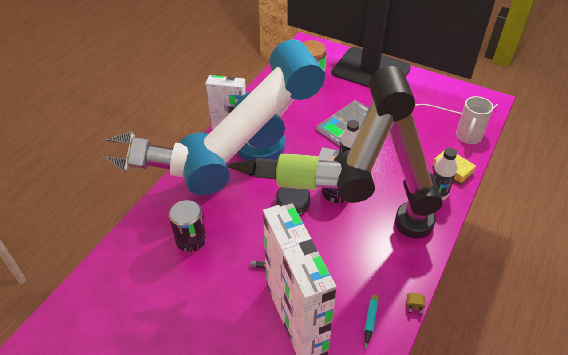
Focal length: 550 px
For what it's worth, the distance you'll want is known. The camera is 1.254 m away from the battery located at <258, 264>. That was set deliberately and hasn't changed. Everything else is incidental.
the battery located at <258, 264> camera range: 1.254 m
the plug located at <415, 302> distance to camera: 1.172 m
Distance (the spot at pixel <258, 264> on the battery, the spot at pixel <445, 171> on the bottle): 0.501 m
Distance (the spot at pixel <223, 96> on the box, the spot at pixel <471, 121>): 0.674 m
